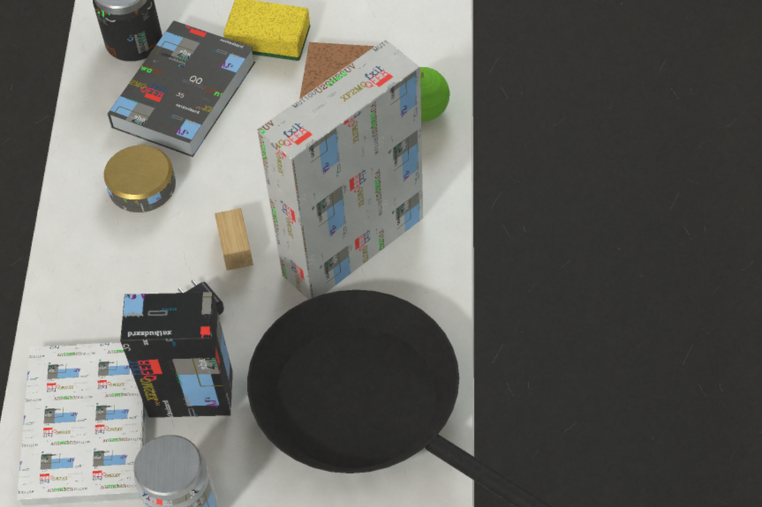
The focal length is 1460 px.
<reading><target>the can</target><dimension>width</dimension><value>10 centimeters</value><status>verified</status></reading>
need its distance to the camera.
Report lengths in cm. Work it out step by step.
Real size = 10.0 cm (your figure)
Endpoints: (108, 189), (172, 167)
Apparent size = √((172 - 108)² + (189 - 167)²) = 68 px
Depth = focal length · real size / apparent size = 1460 · 10.0 / 68 = 214.7 cm
